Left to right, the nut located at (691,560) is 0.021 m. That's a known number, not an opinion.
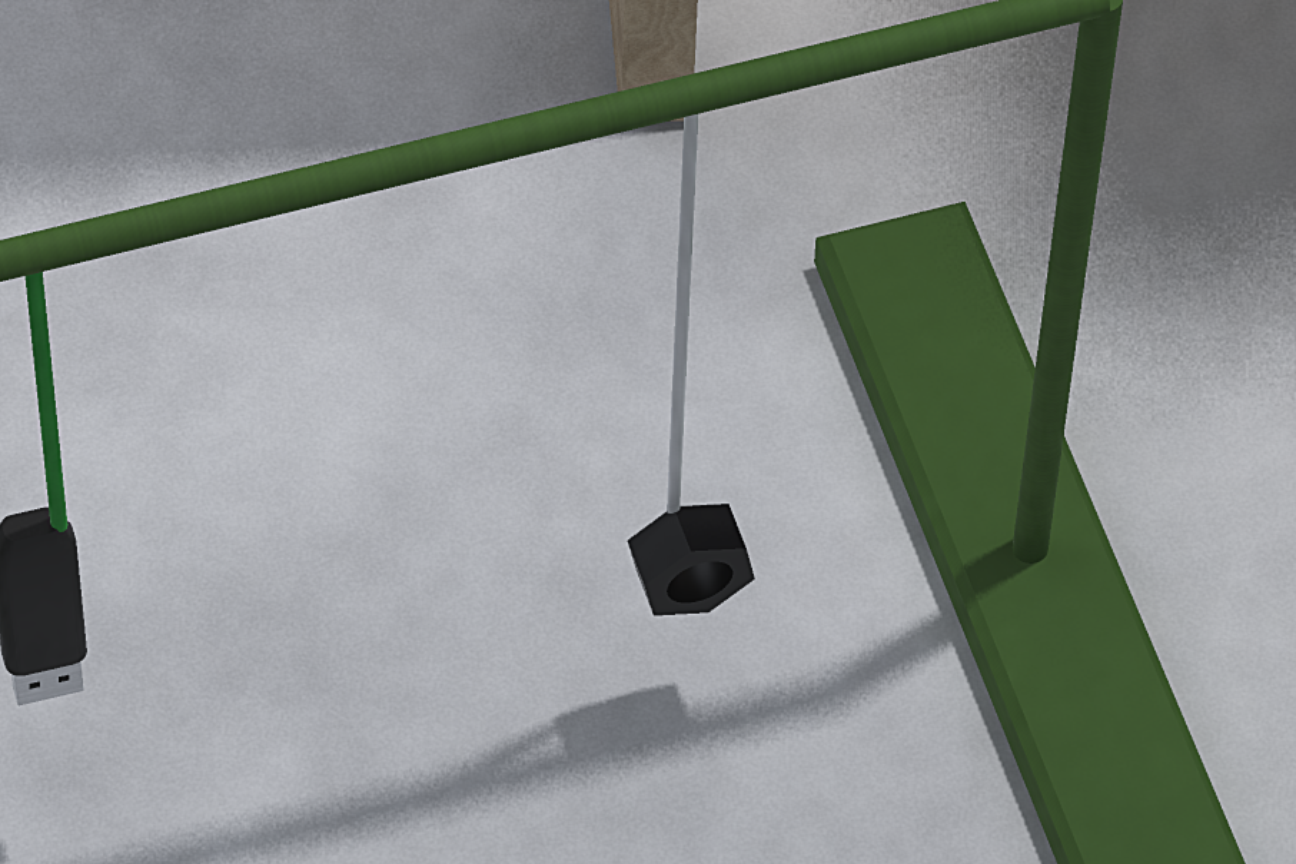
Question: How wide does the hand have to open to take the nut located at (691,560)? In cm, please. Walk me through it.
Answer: Actual span = 2.1 cm, as given
So the width is 2.1 cm.
